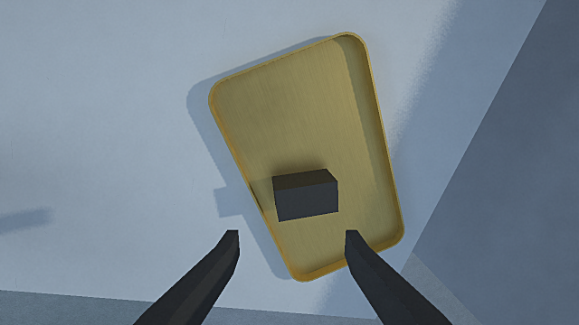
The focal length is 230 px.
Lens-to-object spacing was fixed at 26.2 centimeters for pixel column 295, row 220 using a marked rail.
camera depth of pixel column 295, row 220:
26.2 centimeters.
